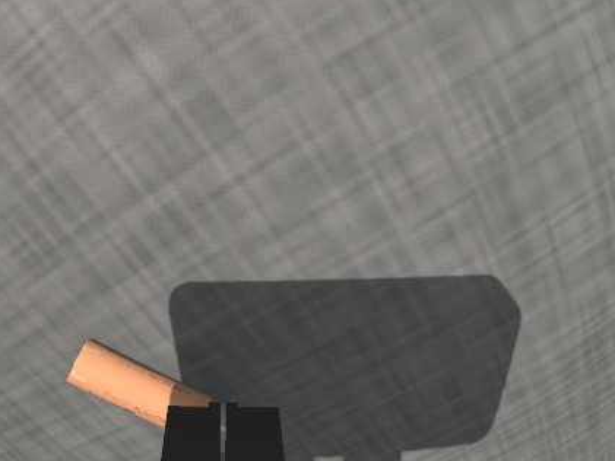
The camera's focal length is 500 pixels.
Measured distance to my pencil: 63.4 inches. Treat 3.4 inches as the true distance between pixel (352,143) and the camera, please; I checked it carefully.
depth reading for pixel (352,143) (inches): 3.4
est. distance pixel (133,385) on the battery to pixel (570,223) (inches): 3.9
